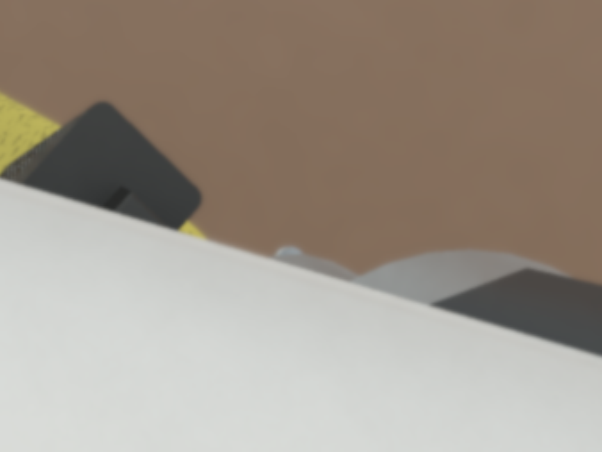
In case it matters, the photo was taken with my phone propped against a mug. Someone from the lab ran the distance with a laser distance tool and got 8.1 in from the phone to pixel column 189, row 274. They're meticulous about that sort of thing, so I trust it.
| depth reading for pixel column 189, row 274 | 8.1 in |
